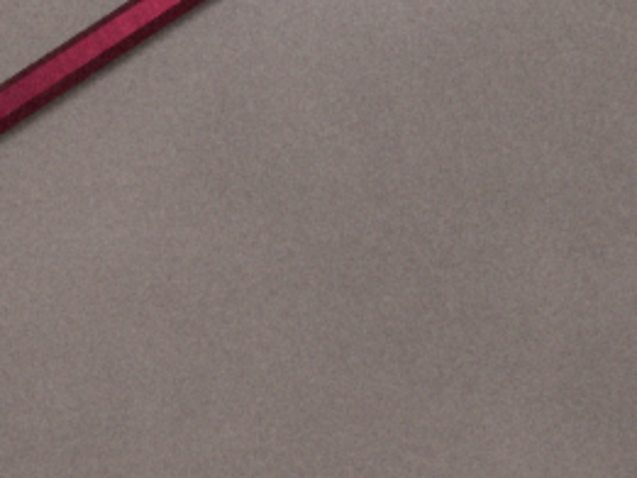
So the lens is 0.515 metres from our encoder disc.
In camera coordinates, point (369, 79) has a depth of 0.201 metres.
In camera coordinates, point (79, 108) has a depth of 0.192 metres.
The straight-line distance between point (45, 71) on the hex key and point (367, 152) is 0.04 metres.
